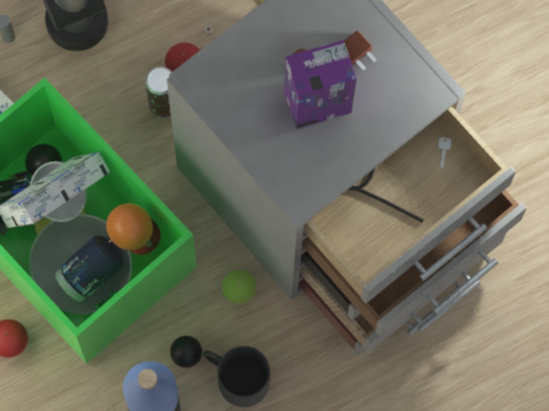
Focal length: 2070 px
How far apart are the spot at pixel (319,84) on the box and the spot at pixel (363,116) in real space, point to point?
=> 0.18 m
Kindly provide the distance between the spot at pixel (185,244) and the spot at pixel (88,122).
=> 0.39 m
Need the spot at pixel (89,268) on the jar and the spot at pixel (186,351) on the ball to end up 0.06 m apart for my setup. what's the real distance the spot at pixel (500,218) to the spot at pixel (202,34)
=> 0.76 m
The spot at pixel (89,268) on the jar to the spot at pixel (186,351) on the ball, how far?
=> 0.22 m
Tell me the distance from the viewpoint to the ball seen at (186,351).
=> 3.59 m
